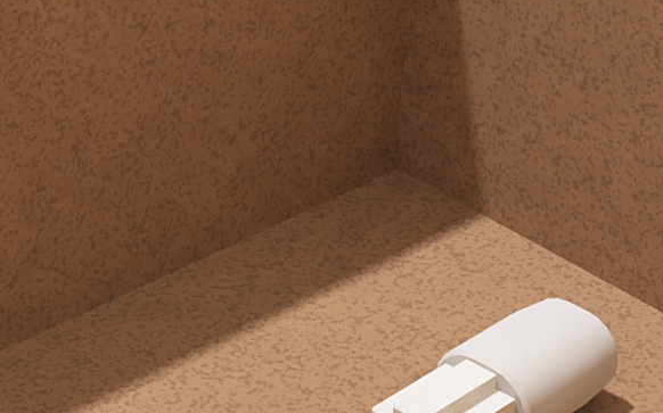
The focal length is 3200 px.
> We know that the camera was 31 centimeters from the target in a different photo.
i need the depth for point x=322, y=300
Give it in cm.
45 centimeters
